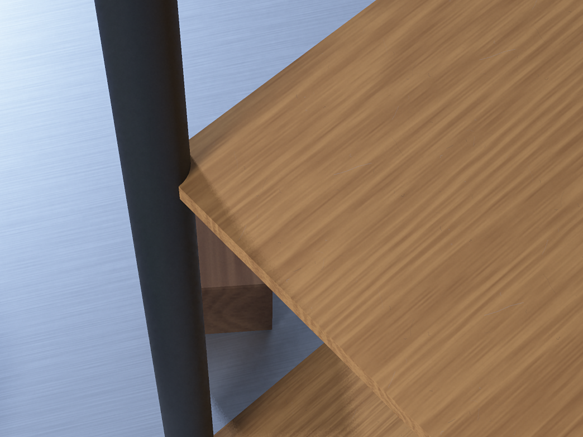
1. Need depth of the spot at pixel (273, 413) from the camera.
64.9 centimeters or so.
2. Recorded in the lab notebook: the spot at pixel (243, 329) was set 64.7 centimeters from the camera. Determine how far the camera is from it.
The depth is 64.7 centimeters.
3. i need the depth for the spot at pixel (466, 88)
43 centimeters.
